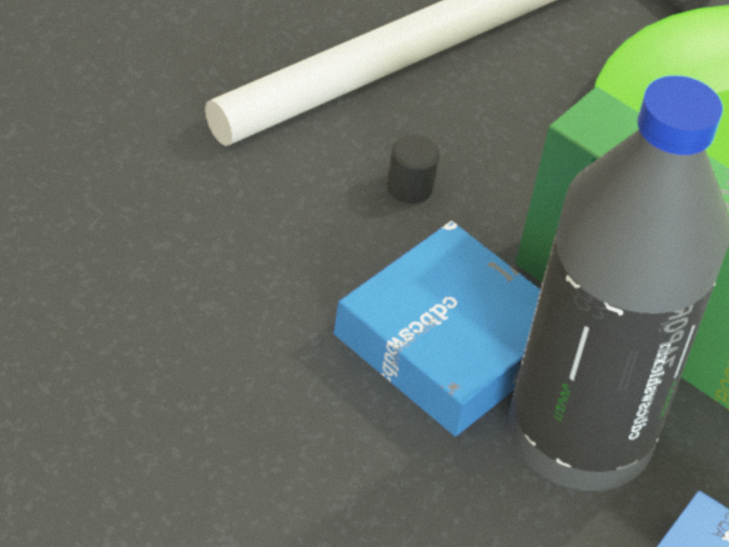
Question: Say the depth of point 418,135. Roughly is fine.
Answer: It's roughly 38 inches from the lens.

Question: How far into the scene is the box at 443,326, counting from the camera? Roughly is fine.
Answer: Its depth is about 35 inches.

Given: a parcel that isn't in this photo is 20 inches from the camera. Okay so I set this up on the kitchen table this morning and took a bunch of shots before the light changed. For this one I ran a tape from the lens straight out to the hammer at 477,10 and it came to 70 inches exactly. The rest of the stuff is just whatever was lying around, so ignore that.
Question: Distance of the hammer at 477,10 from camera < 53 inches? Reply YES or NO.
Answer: NO

